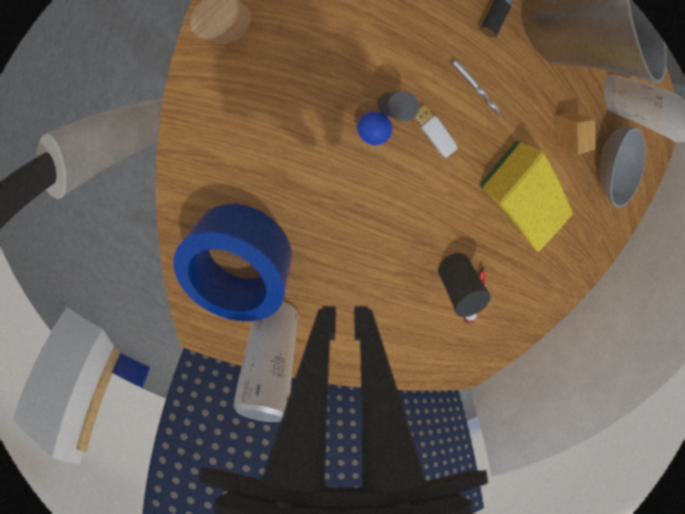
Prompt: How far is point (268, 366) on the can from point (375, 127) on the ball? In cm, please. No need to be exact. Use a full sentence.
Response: The straight-line distance between point (268, 366) on the can and point (375, 127) on the ball is 22 cm.

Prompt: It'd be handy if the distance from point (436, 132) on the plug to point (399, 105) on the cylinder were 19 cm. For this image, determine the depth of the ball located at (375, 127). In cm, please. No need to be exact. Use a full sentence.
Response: Relative to the camera, the ball located at (375, 127) sits at a depth of 14 cm.

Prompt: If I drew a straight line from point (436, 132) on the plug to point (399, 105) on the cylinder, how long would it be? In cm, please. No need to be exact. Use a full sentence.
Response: In the real scene, point (436, 132) on the plug and point (399, 105) on the cylinder are separated by 6 cm, point to point.

